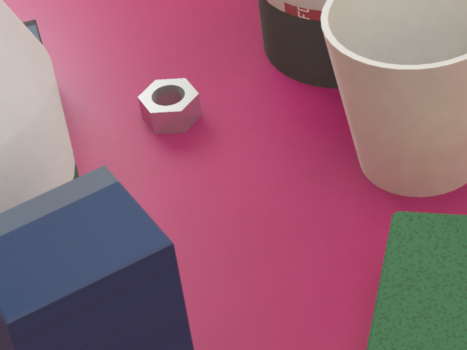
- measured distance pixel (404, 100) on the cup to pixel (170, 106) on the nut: 13.7 centimetres
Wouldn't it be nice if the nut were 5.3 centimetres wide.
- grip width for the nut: 2.9 centimetres
